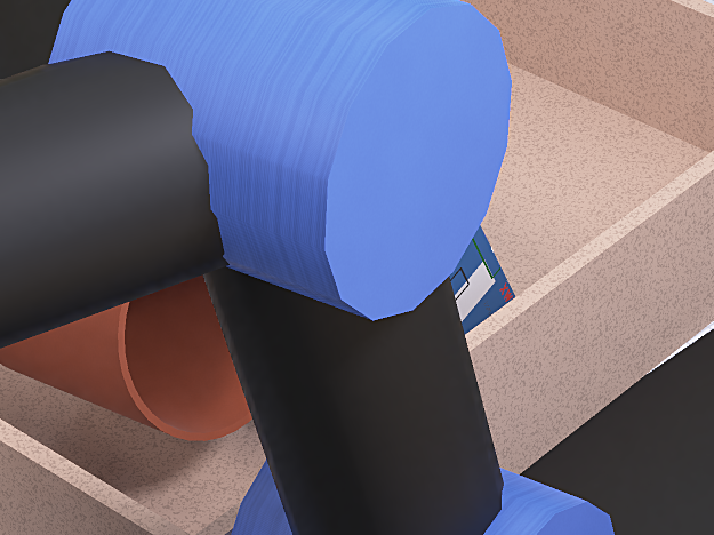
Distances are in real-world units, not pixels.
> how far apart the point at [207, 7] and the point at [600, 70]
The direct distance between the point at [207, 7] and the point at [600, 70] works out to 56.7 cm.
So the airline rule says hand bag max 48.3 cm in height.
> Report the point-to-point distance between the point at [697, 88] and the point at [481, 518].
The segment joining the point at [697, 88] and the point at [481, 518] has a length of 42.1 cm.
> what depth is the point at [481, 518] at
The camera is separated from the point at [481, 518] by 97.3 cm.
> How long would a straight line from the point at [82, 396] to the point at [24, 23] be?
In the real scene, the point at [82, 396] and the point at [24, 23] are separated by 36.2 cm, point to point.
